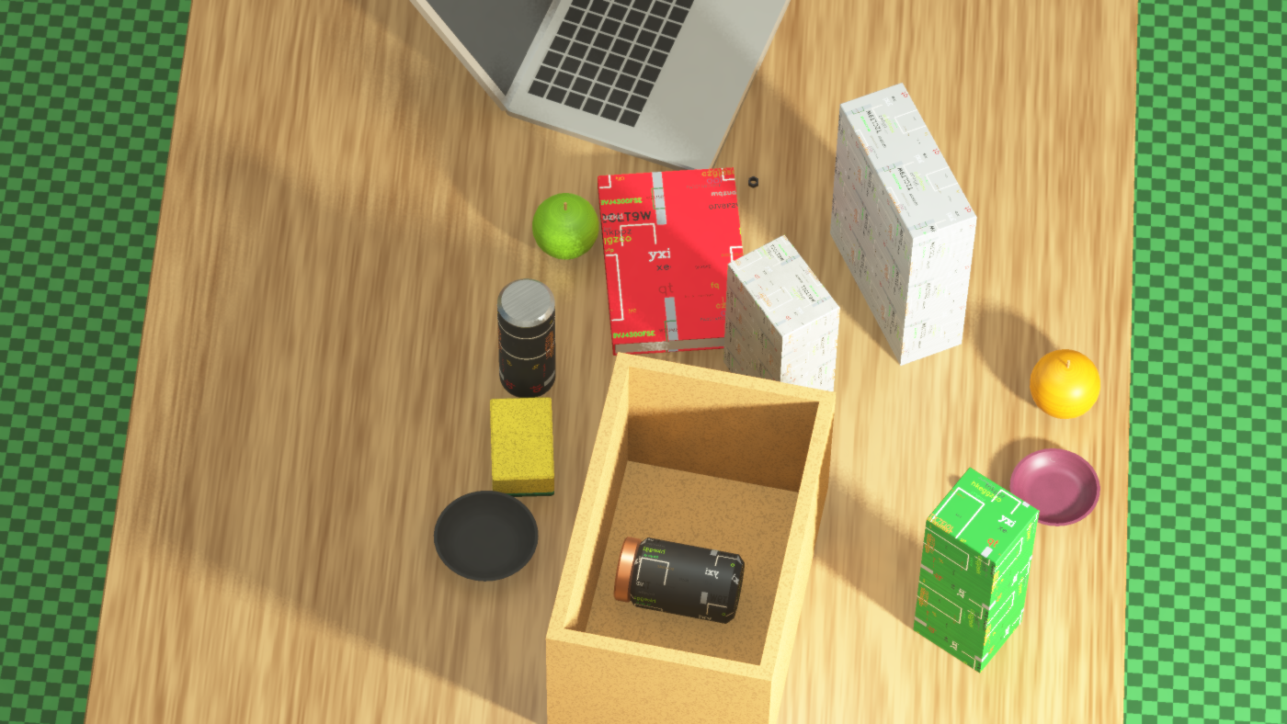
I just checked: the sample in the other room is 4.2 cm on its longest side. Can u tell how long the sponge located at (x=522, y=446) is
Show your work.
Depth ≈ 443.9 cm
Endpoints: (520, 398), (523, 496)
Size in pixels = √((523 − 520)² + (496 − 398)²) = 98 px
Focal length ≈ 4800 px
Real size = depth × size in pixels / focal length = 443.9 × 98 / 4800 = 9.1 cm
